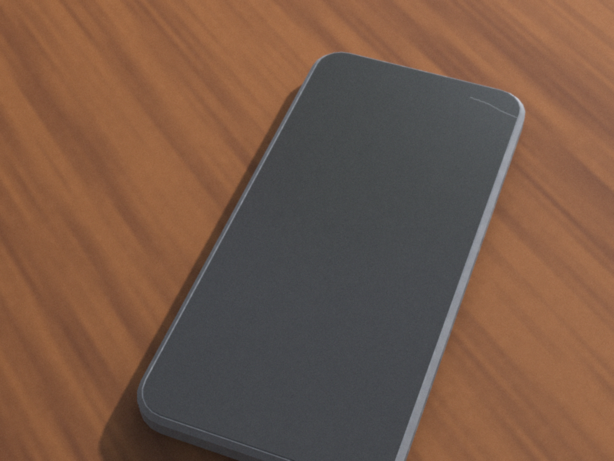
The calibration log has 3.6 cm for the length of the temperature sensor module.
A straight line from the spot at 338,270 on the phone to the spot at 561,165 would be 8.7 cm long.
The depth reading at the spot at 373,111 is 35.2 cm.
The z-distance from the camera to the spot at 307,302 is 30.5 cm.
